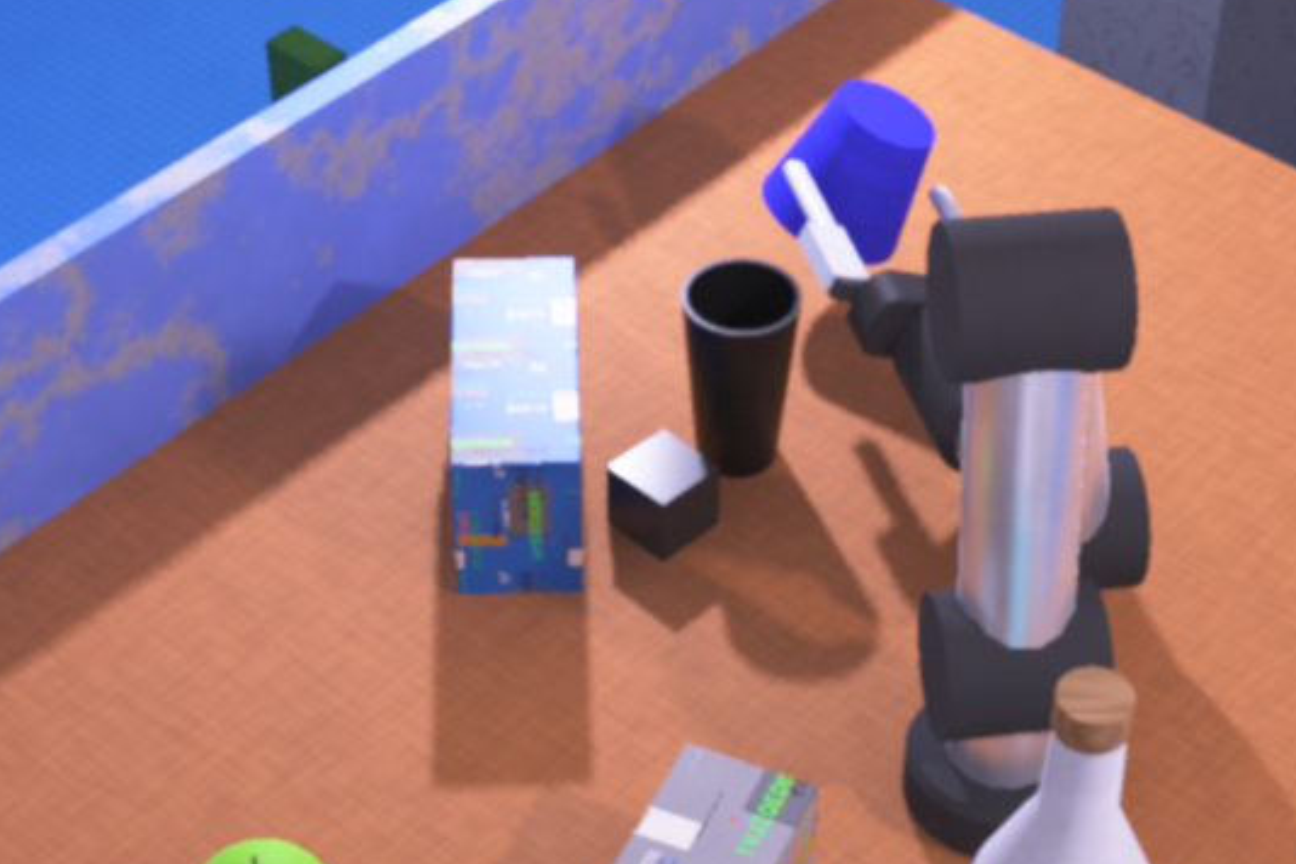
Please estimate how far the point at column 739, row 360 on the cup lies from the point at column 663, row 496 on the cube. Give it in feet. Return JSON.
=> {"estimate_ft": 0.3}
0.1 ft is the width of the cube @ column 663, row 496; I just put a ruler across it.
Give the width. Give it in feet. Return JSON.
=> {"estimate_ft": 0.1}
